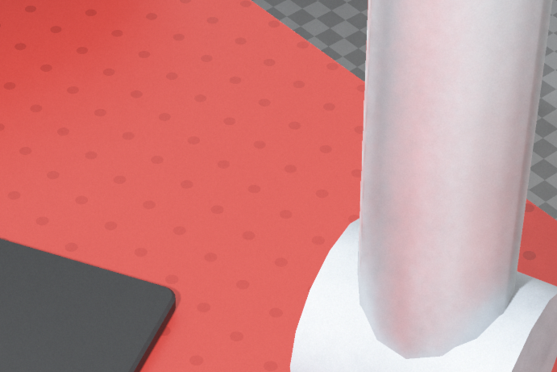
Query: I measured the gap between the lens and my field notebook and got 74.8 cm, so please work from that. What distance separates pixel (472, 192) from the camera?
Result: about 80.4 cm
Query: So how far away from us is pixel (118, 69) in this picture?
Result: about 130.5 cm
